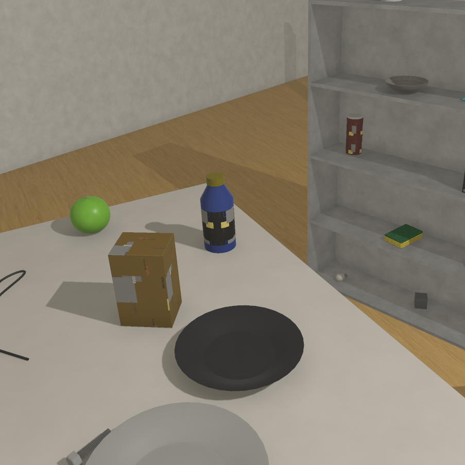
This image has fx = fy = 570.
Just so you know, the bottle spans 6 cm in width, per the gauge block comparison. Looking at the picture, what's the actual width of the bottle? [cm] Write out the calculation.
Physical span ~ 6.0 cm, as given
No estimate is needed, so the answer is 6.0 cm.
